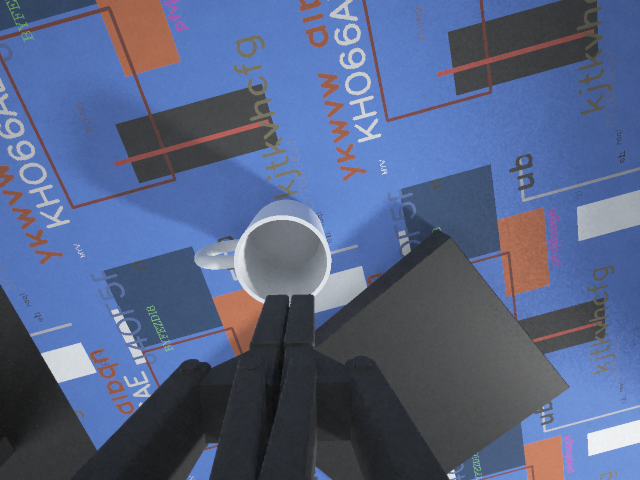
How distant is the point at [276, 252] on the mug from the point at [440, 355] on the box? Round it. 19 cm
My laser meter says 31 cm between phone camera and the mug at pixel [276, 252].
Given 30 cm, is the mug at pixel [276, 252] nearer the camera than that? no
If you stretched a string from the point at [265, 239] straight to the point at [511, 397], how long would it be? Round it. 31 cm
